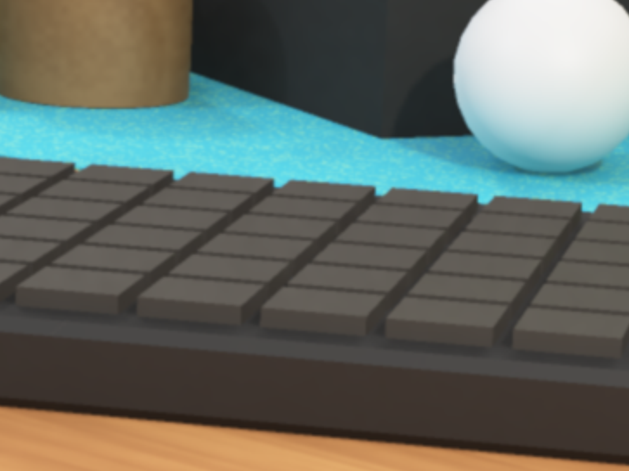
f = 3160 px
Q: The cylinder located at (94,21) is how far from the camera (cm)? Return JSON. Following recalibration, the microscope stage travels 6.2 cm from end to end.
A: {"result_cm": 75.7}
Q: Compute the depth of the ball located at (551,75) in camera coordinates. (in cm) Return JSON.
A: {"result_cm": 67.6}
